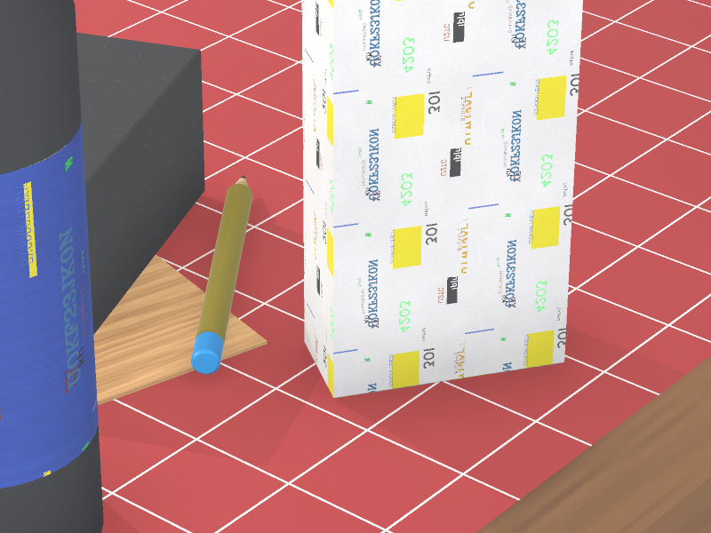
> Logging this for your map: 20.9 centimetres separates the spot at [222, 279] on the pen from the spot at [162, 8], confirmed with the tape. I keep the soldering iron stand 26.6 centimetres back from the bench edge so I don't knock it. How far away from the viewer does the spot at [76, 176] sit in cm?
60 centimetres.
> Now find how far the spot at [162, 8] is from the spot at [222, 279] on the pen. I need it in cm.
20.9 centimetres.
